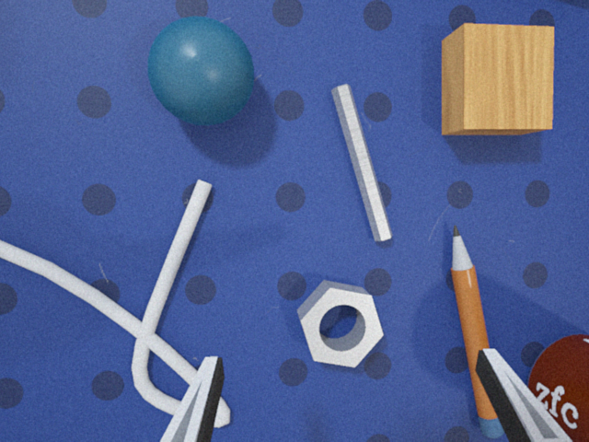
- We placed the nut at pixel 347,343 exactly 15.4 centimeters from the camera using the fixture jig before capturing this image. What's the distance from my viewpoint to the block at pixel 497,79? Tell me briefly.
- Depth: 14.2 centimeters.
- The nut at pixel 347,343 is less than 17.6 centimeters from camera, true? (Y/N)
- Y
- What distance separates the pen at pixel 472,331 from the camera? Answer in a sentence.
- It's 15.8 centimeters away.
